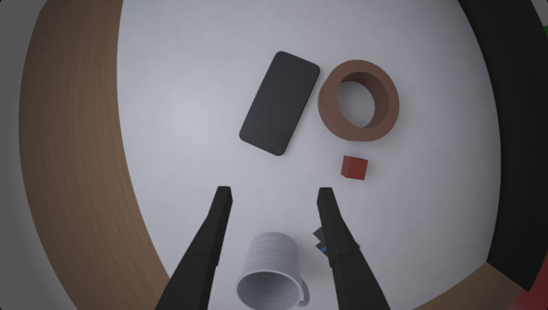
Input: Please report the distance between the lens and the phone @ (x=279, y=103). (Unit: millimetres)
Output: 274 mm.
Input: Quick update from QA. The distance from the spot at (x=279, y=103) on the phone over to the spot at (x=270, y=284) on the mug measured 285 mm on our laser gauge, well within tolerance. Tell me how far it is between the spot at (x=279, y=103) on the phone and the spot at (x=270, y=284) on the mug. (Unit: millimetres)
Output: 285 mm.
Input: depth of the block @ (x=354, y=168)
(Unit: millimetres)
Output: 254 mm.
